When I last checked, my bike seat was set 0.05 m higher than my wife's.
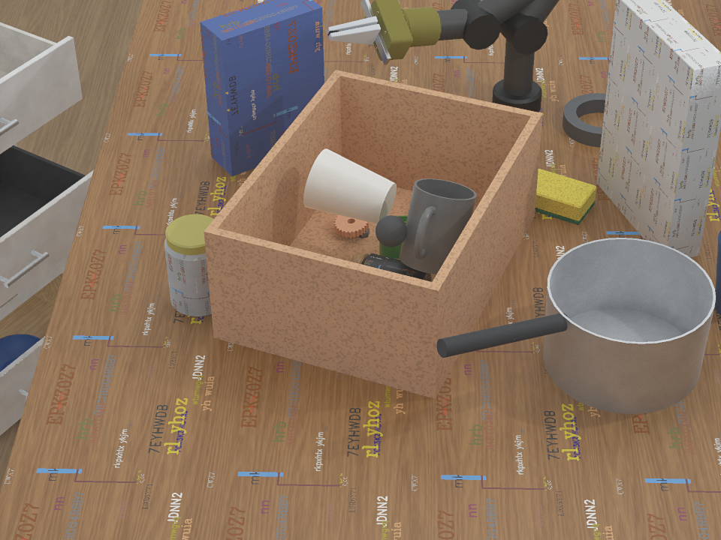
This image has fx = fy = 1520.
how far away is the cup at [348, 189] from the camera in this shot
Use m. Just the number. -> 1.94
